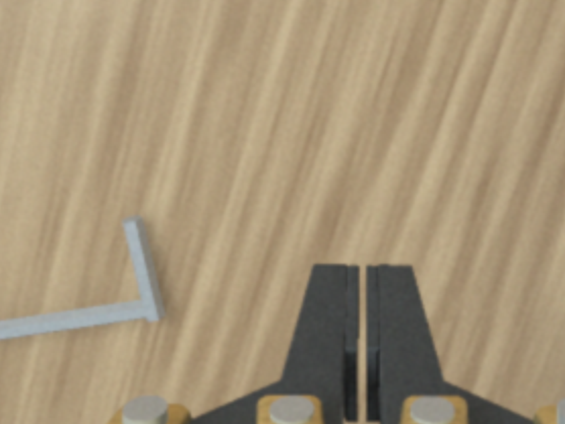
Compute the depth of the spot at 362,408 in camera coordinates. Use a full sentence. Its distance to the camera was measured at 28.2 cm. The distance between the lens and the spot at 362,408 is 28.2 cm.
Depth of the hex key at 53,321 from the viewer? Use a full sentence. The scene depth at the hex key at 53,321 is 27.3 cm.
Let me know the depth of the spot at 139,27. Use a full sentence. The camera is separated from the spot at 139,27 by 24.3 cm.
